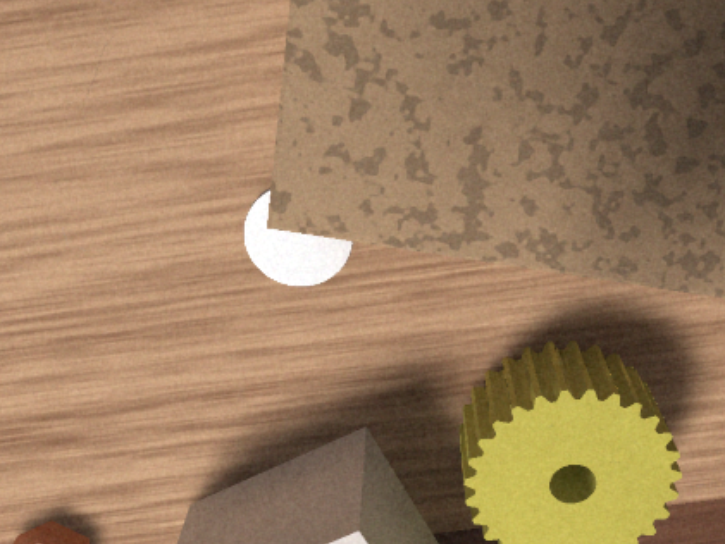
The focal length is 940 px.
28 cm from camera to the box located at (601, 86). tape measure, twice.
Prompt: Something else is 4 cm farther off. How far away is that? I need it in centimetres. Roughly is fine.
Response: It works out to 32 cm.

